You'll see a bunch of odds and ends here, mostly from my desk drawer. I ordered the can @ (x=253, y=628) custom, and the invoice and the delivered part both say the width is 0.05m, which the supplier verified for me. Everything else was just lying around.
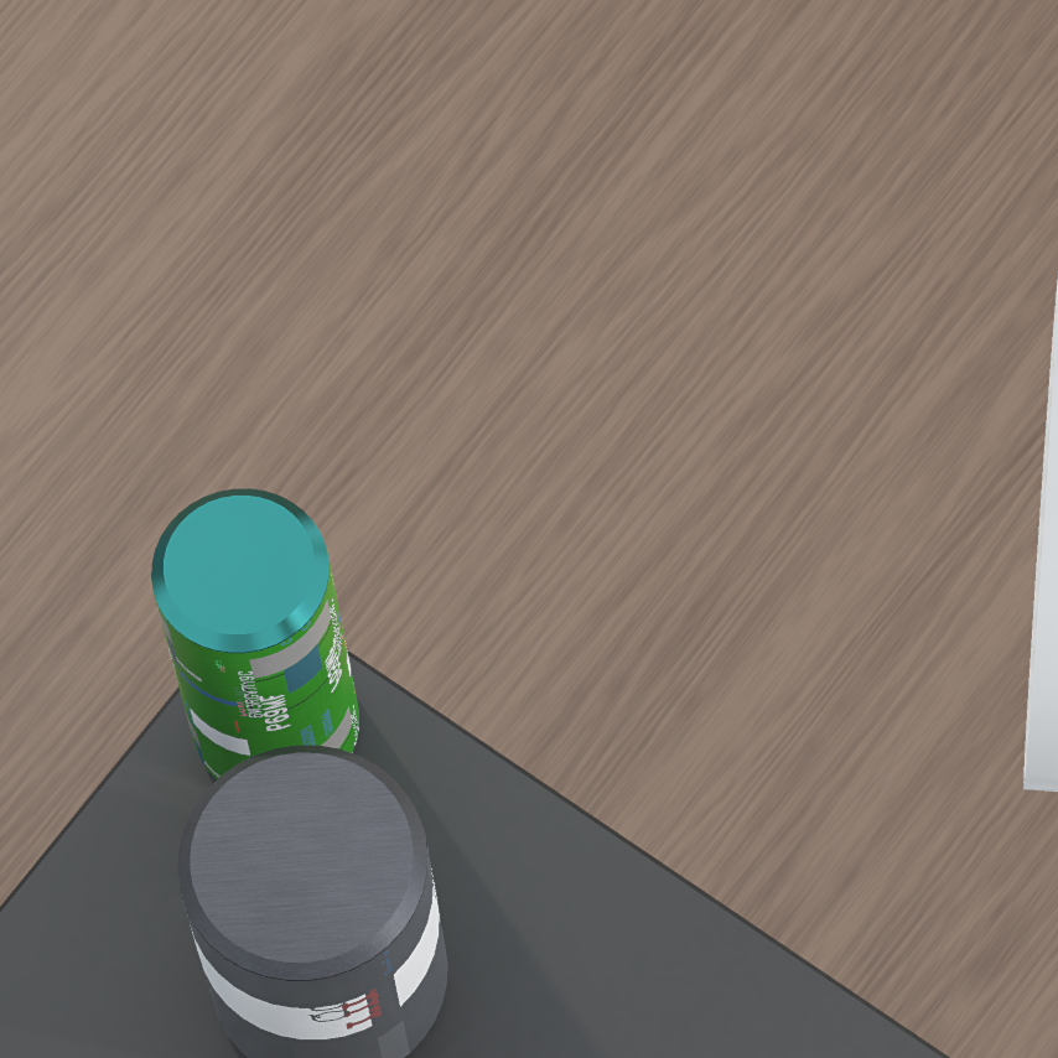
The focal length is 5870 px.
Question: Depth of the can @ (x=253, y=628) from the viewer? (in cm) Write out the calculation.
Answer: Physical size ≈ 5.0 cm (given)
Endpoints: (167, 645), (339, 611)
Apparent size = √((339 - 167)² + (645 - 611)²) = 175 px
Depth = focal length × physical size / apparent size = 5870 × 5.0 / 175 = 167.7 cm
